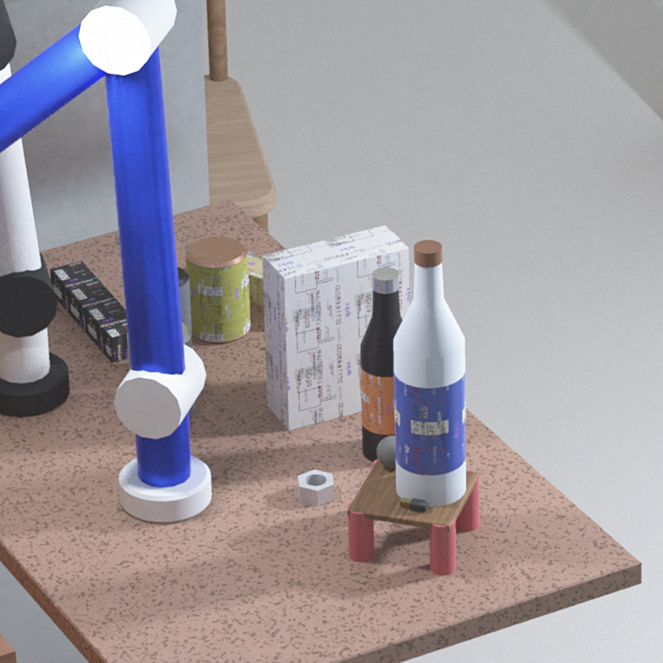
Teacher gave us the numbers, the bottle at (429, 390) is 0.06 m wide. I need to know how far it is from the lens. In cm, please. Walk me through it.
Real size = 6.0 cm (your figure)
Edge pixels: (394, 373), (464, 373)
Size in pixels = 464 - 394 = 70 px
Focal length ~ 4100 px
Depth = focal length * real size / size in pixels = 4100 * 6.0 / 70 = 351.4 cm
